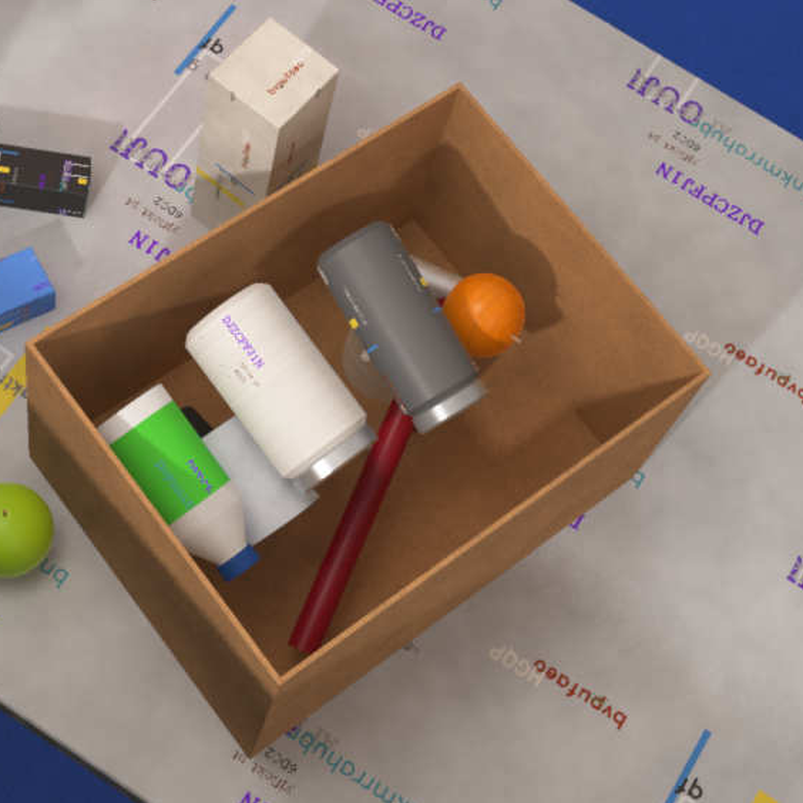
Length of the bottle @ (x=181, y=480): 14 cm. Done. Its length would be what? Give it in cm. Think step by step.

True size: about 14.0 cm (from the question)
Answer: 14.0 cm
